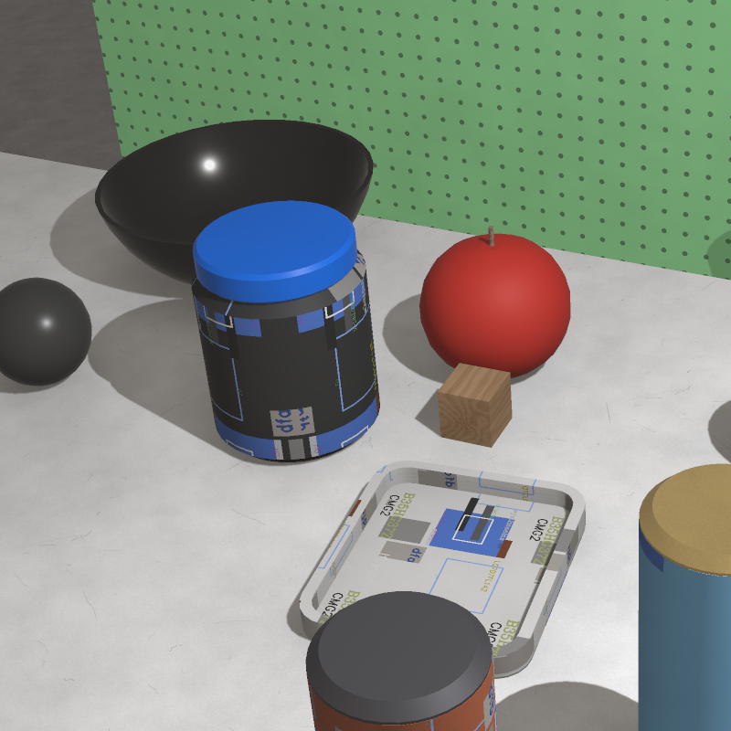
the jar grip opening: 8 cm
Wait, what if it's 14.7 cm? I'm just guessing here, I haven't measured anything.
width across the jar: 8 cm
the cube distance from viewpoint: 73.6 cm
